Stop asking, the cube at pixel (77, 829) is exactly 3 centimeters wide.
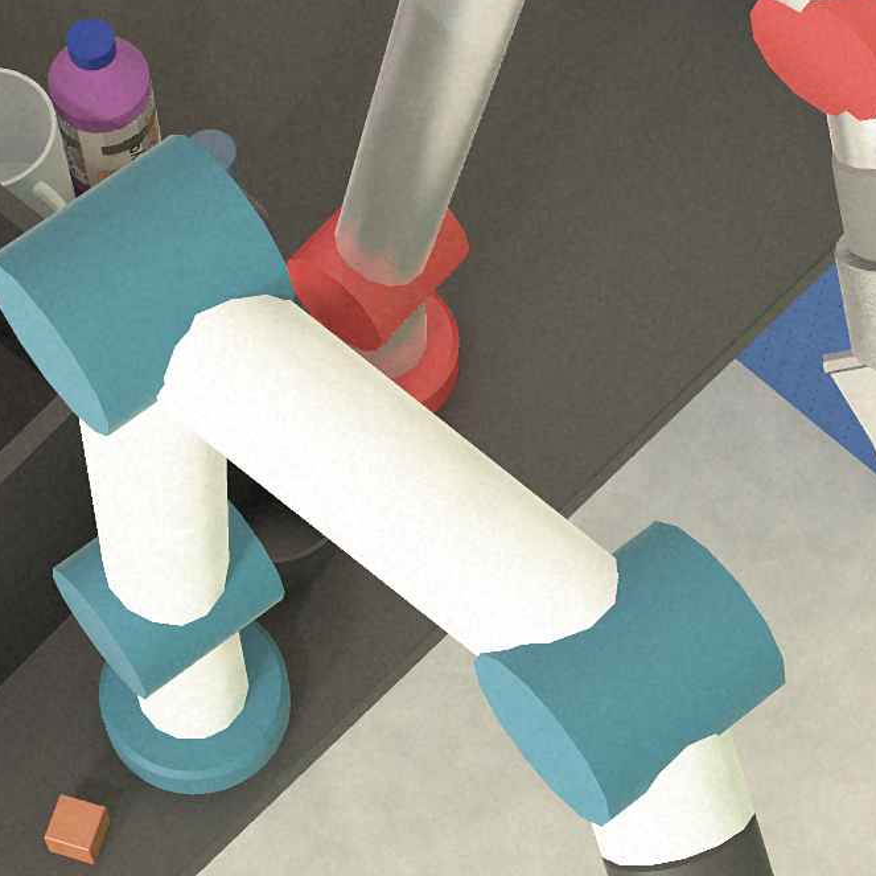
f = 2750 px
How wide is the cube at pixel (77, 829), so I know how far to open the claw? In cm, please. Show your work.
Physical size ≈ 3.0 cm (your figure)
There's nothing to calculate: the width is 3.0 cm.
